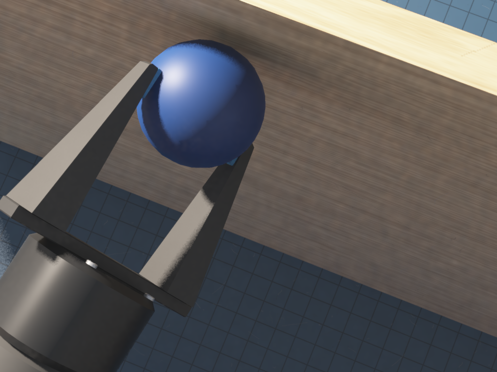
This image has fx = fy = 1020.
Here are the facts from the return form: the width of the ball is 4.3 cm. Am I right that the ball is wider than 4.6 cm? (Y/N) N
